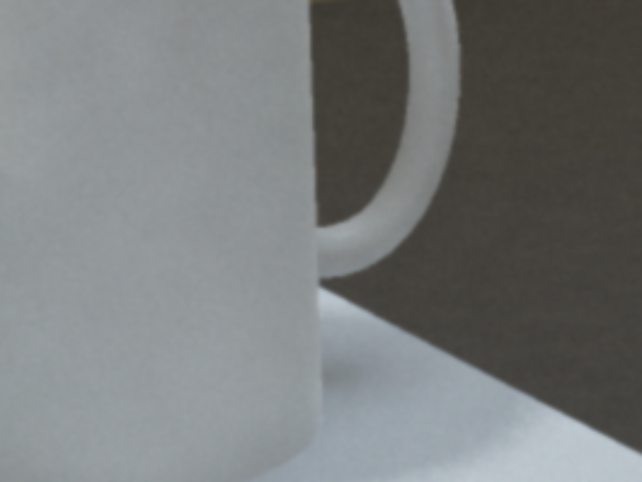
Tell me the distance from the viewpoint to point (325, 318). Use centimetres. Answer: Roughly 67.6cm
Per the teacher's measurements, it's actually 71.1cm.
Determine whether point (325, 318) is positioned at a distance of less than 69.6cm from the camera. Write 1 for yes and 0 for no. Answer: 0
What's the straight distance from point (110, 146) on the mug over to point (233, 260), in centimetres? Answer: Roughly 3.6cm
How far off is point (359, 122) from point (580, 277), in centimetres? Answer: Roughly 69.4cm
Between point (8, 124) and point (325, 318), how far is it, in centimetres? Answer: Roughly 14.1cm
